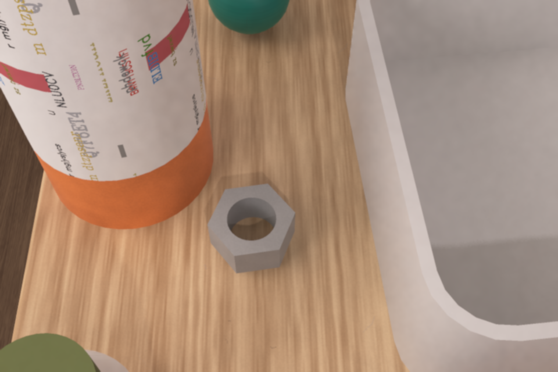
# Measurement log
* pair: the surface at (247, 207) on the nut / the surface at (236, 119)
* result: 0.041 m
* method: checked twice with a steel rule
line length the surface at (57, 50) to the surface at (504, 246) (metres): 0.145
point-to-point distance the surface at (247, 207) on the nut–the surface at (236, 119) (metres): 0.041
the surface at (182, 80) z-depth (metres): 0.185
